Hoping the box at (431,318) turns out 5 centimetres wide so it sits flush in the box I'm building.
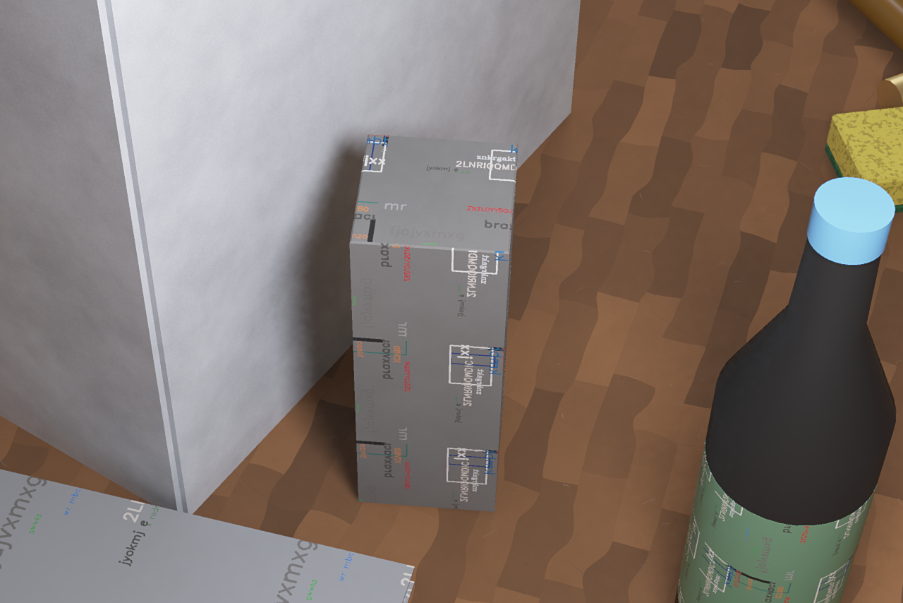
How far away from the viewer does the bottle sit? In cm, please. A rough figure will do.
73 centimetres
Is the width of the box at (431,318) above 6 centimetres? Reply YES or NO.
YES
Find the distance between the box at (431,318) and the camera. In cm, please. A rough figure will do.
84 centimetres
